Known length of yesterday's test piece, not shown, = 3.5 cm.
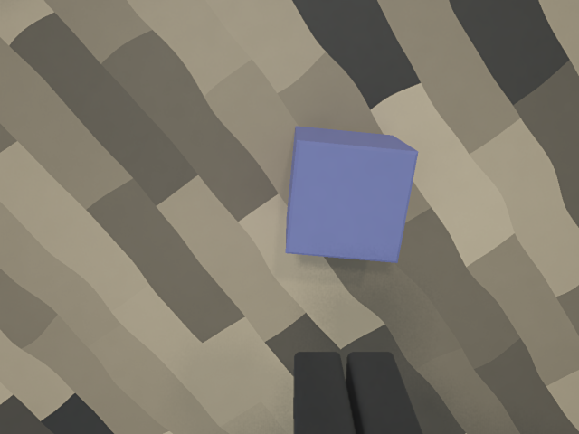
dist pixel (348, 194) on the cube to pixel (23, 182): 11 cm
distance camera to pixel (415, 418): 6 cm
